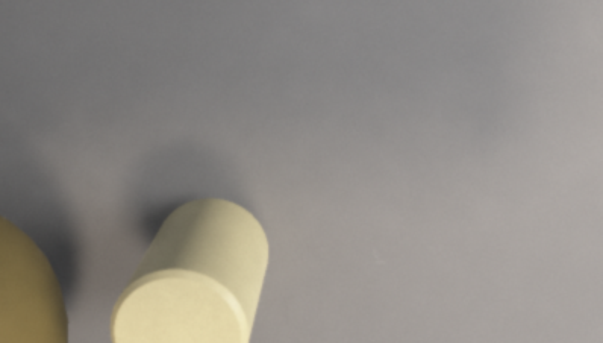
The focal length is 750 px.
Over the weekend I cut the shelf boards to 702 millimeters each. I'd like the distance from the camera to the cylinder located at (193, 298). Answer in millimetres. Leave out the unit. 153
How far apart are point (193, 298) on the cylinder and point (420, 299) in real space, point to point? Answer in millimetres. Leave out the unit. 68
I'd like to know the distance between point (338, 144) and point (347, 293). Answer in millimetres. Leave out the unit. 40
